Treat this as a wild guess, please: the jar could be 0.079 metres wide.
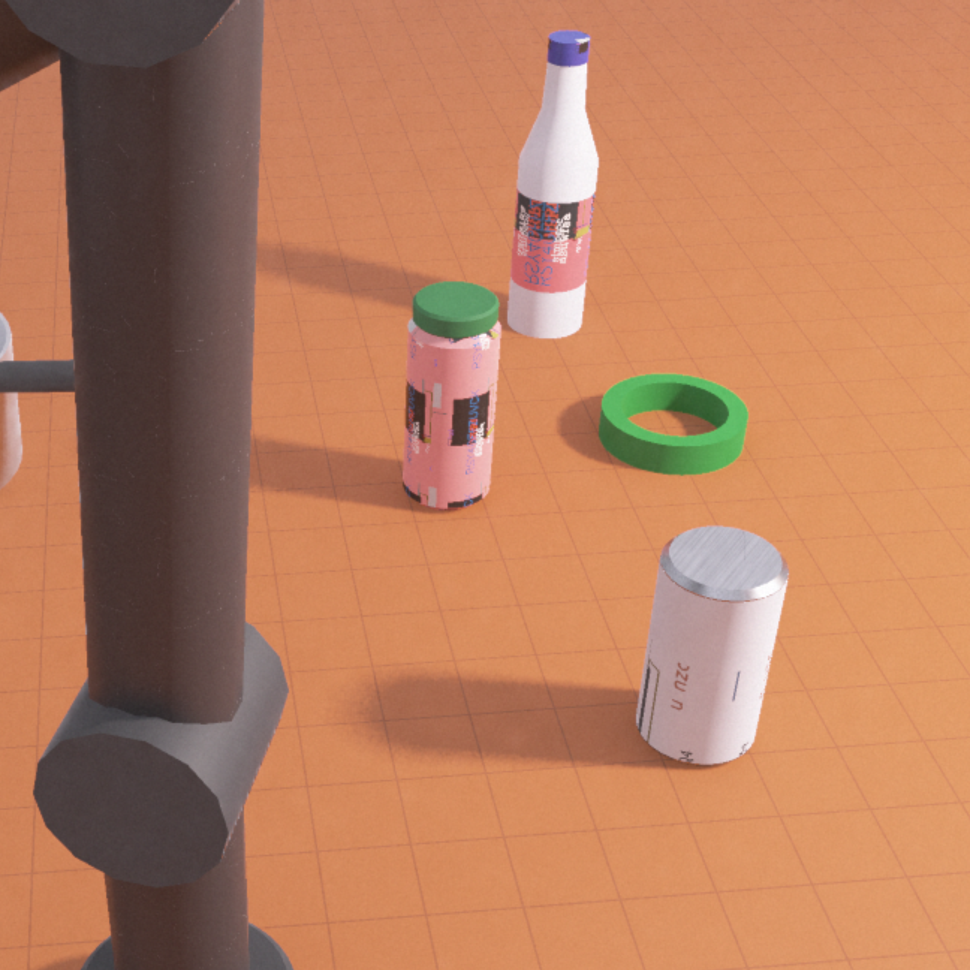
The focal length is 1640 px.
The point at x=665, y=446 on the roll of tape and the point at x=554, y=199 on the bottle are 0.232 metres apart.
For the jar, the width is 0.057 metres.
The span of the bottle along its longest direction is 0.236 metres.
